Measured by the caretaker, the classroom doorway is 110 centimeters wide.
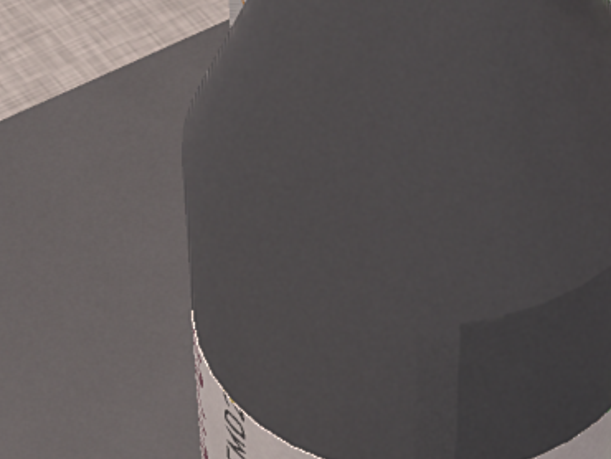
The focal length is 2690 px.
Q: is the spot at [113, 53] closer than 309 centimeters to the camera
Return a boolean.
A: true
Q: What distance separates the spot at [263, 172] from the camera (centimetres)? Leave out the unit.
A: 39
